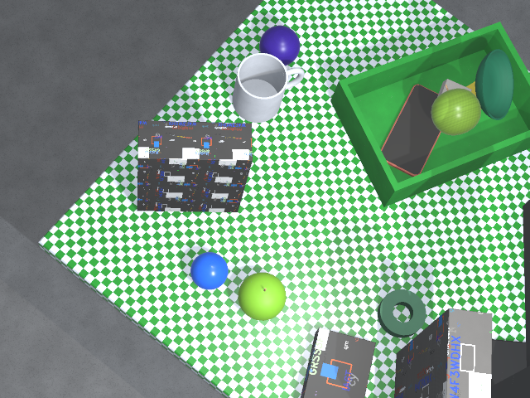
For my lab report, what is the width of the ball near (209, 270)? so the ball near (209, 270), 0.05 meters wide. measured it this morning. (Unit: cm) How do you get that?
Physical span = 5.0 cm (as stated)
No estimate is needed, so the answer is 5.0 cm.
